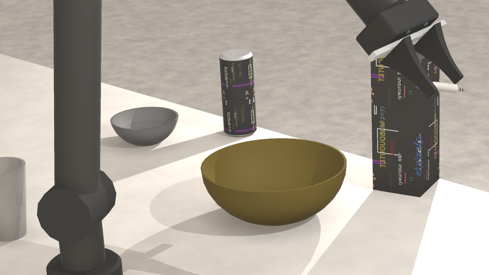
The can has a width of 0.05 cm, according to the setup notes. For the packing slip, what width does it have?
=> About 0.05 m, going by the photo. Is 0.05 cm a typo?
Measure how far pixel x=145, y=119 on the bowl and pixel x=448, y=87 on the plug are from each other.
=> It's about 0.82 m.
